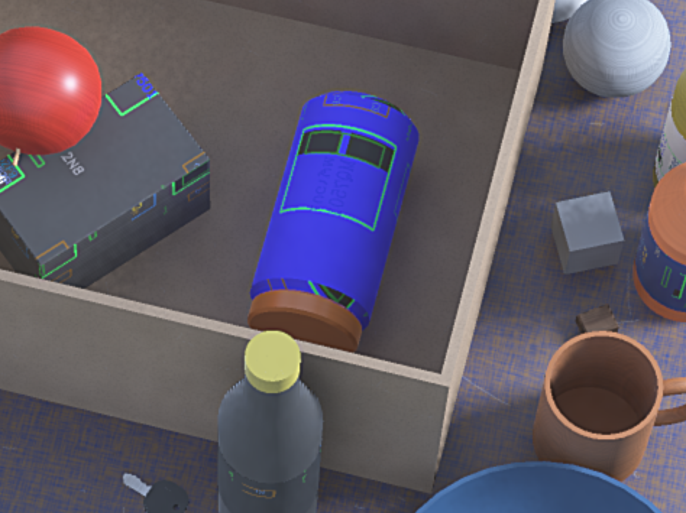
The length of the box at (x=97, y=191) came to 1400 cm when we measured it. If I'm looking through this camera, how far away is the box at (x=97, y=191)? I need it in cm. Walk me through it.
1400 cm can't be right, so I'll go by the picture.
Real size ≈ 13.7 cm
Opposite edges: (1, 250), (187, 132)
Size in the image = sqrt((187 - 1)^2 + (250 - 132)^2) = 220 px
Focal length ≈ 3290 px
Depth = focal length * real size / size in the image = 3290 * 13.7 / 220 = 204.9 cm
